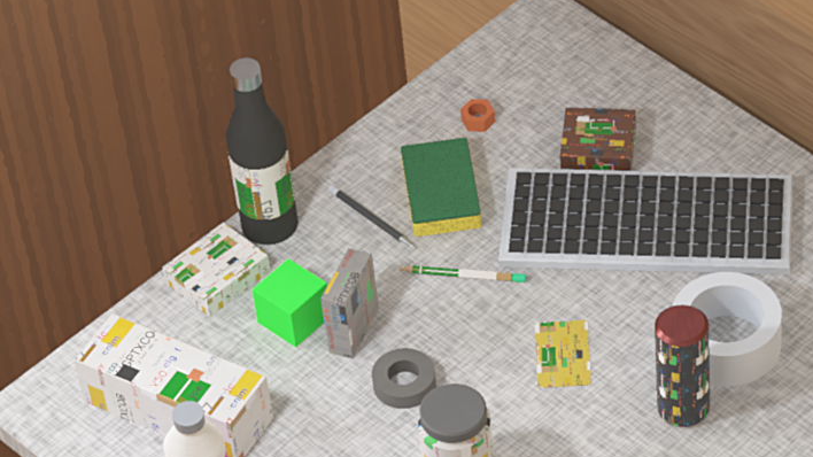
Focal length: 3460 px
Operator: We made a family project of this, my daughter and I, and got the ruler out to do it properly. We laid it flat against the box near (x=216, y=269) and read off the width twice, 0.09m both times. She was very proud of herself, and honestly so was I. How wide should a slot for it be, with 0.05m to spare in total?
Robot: 0.14m
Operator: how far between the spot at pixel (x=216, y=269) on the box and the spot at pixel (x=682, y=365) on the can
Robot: roughly 0.52m
